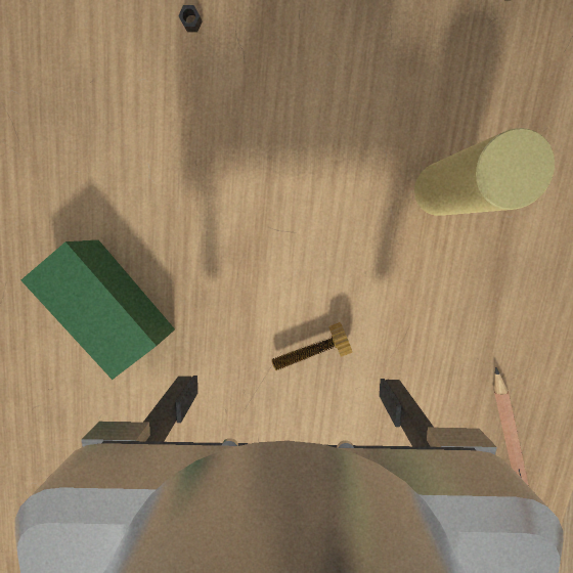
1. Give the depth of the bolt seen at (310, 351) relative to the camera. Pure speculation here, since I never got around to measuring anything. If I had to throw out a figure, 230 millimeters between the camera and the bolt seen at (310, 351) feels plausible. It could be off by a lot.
186 millimeters
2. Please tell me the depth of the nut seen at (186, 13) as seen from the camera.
163 millimeters
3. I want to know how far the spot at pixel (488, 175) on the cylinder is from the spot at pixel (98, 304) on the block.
189 millimeters
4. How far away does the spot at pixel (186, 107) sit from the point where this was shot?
174 millimeters
